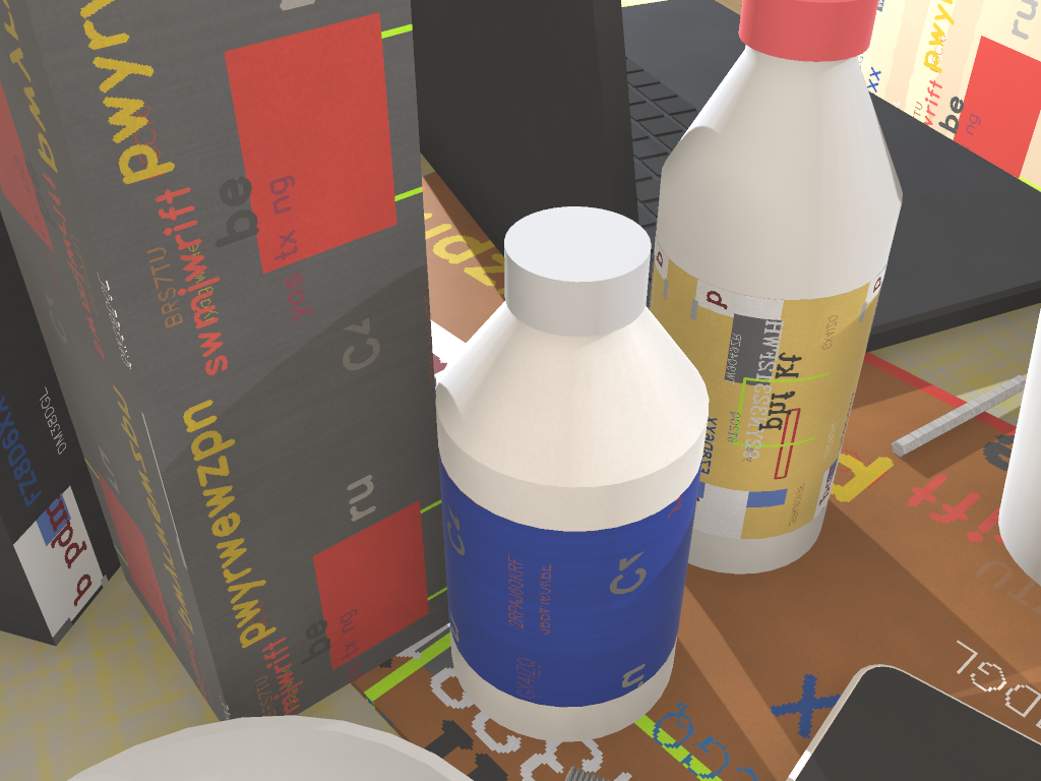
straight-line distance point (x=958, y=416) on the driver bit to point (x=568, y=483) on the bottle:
206 millimetres
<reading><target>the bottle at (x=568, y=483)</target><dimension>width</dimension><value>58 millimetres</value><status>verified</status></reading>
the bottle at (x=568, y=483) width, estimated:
58 millimetres
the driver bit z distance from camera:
368 millimetres
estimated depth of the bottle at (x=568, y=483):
219 millimetres
